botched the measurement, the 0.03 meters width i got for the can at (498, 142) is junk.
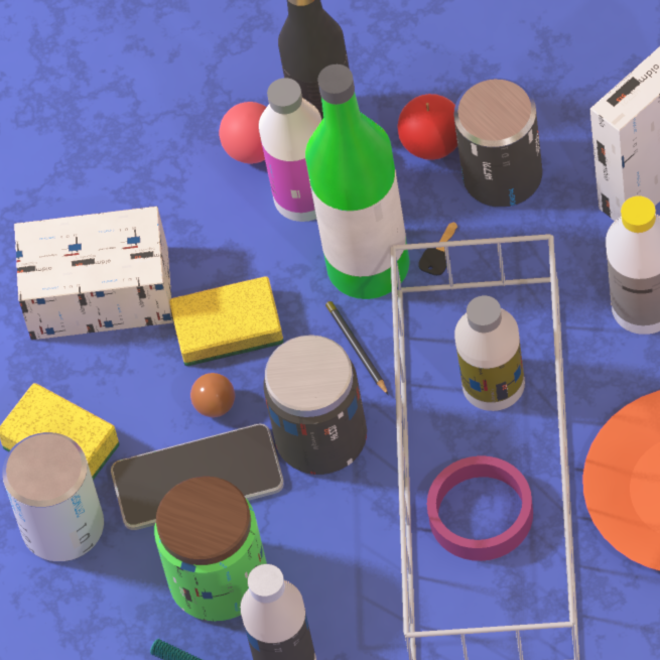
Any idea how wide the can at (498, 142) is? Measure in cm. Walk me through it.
Depth ≈ 400.0 cm
Endpoints: (458, 147), (538, 138)
Apparent size = √((538 − 458)² + (147 − 138)²) = 81 px
Focal length ≈ 4450 px
Real size = depth × apparent size / focal length = 400.0 × 81 / 4450 = 7.3 cm
